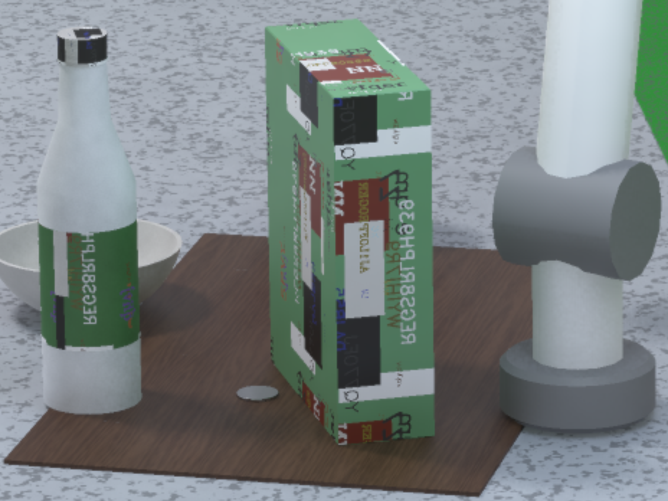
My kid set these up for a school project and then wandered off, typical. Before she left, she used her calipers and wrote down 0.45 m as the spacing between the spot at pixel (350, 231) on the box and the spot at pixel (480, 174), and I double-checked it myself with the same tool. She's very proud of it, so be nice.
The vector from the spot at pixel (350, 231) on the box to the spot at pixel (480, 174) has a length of 0.45 m.
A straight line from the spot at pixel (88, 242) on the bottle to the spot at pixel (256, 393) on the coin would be 0.11 m long.
